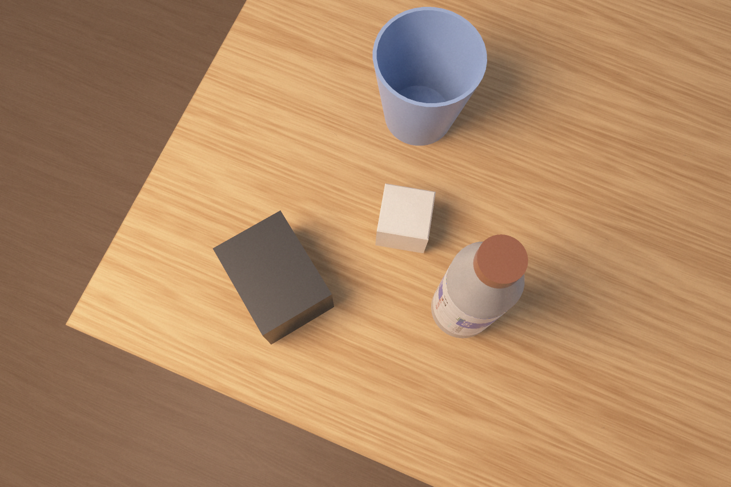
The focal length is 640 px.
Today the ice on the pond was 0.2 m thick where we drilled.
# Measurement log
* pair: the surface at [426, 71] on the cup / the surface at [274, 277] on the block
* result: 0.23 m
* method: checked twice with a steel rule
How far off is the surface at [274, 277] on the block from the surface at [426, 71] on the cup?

0.23 m

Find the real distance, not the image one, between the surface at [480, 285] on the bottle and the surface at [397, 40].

Roughly 0.231 m

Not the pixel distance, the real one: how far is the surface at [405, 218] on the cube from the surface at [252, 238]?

Roughly 0.12 m

